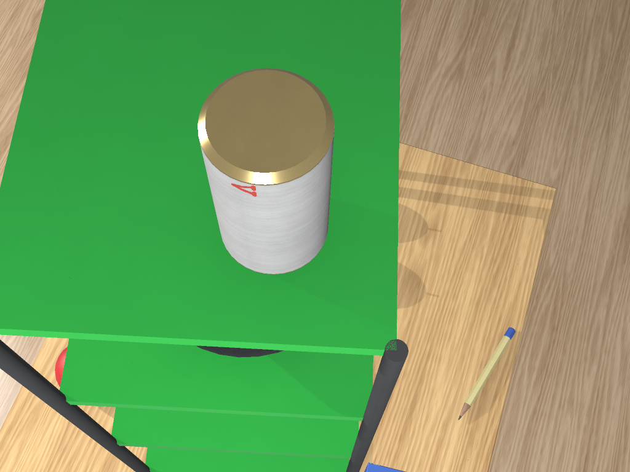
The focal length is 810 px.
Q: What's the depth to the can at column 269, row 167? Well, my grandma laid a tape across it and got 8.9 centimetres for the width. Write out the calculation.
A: Real size = 8.9 cm, as given
Endpoints: (209, 184), (332, 156)
Size in the image = sqrt((332 - 209)^2 + (184 - 156)^2) = 126 px
Depth = focal length * real size / size in the image = 810 * 8.9 / 126 = 57.2 cm
